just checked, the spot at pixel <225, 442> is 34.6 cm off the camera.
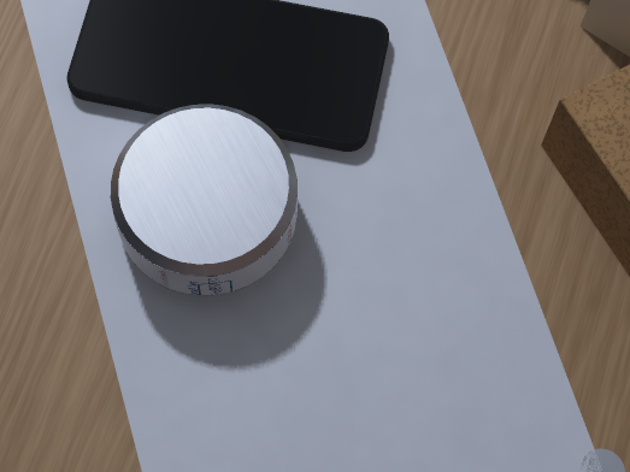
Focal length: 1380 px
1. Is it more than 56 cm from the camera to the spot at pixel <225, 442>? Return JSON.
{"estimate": false}
